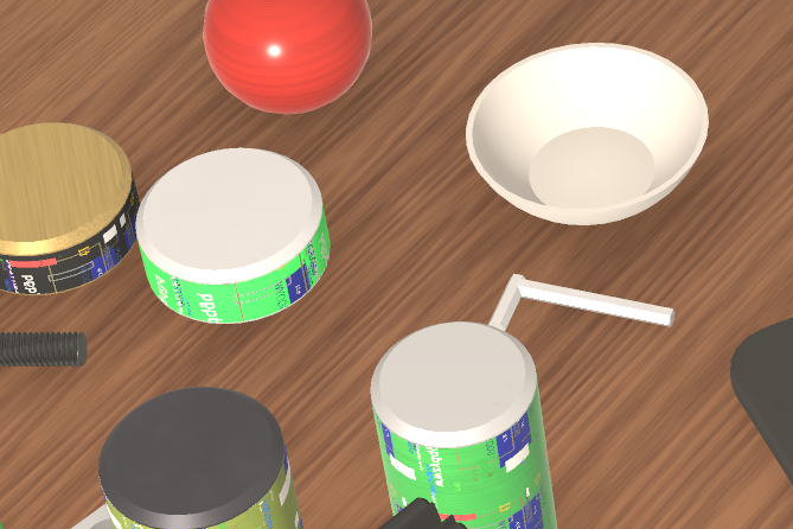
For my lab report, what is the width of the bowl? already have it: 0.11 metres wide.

0.11 metres.

